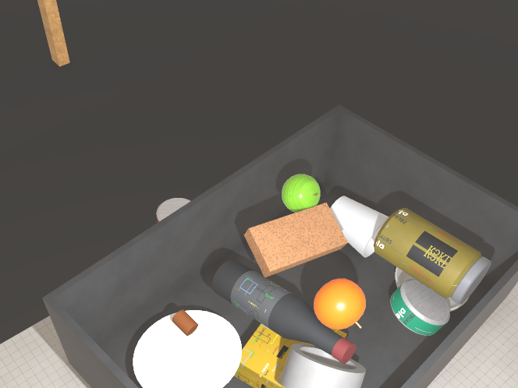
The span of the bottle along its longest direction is 24 centimetres.
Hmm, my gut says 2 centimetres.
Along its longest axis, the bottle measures 24 centimetres.
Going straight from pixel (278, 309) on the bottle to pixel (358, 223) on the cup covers 26 centimetres.
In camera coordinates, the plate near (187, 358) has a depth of 82 centimetres.
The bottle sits 77 centimetres from the camera.
